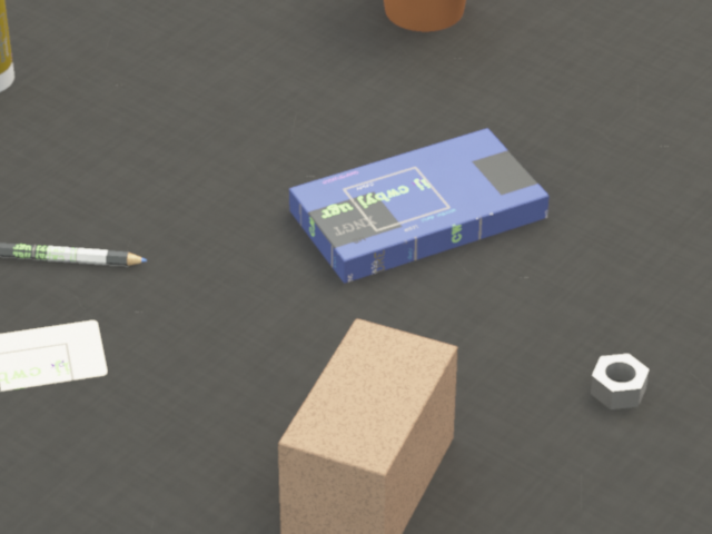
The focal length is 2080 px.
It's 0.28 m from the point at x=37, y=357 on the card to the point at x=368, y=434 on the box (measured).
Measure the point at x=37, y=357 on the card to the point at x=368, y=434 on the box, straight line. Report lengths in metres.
0.28
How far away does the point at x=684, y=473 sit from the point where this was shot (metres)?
1.31
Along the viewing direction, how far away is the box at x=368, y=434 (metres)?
1.23
